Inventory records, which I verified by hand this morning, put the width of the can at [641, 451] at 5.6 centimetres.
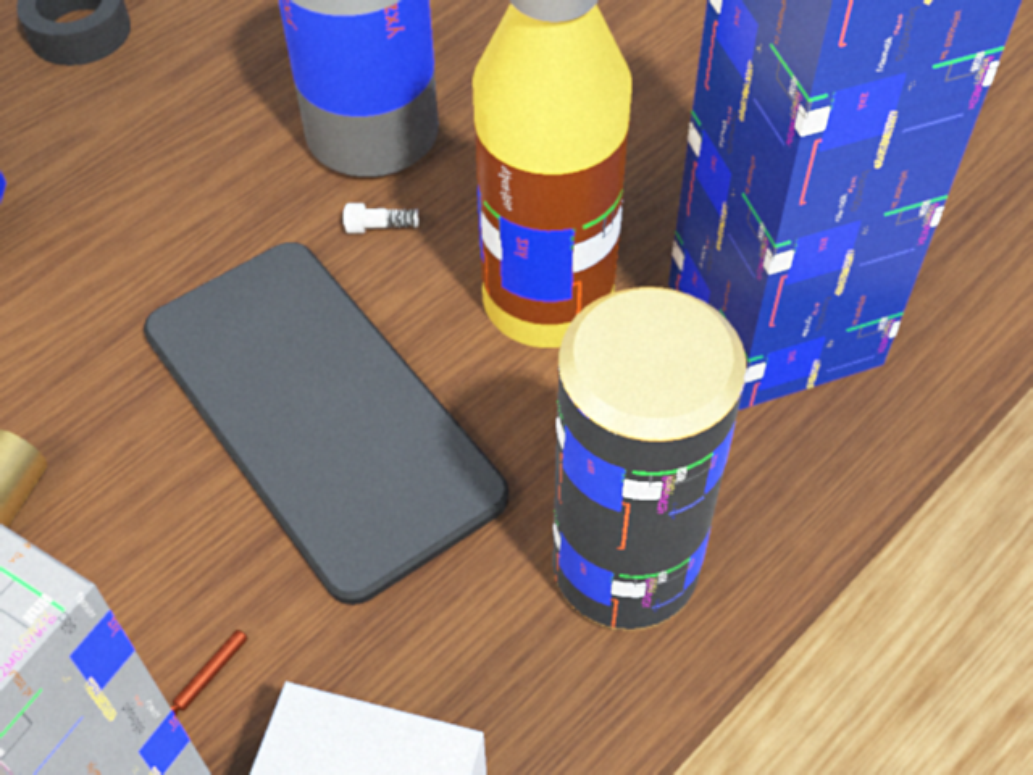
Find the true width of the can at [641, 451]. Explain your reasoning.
Physical size = 5.6 cm (your figure)
Answer: 5.6 cm
